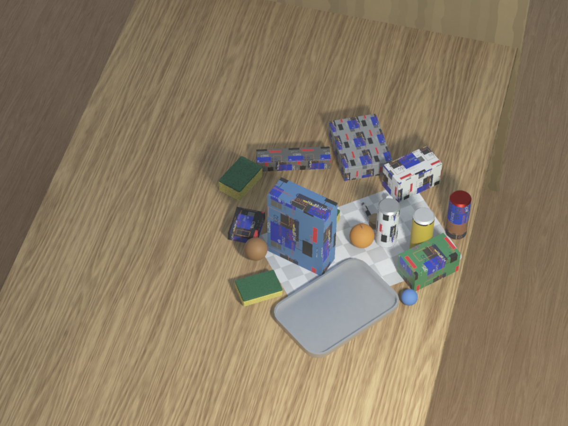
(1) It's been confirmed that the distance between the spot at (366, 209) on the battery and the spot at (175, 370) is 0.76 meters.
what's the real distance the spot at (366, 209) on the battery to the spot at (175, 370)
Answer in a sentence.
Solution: A straight line from the spot at (366, 209) on the battery to the spot at (175, 370) would be 0.76 meters long.
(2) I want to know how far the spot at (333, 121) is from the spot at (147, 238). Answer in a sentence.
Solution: The vector from the spot at (333, 121) to the spot at (147, 238) has a length of 0.67 meters.
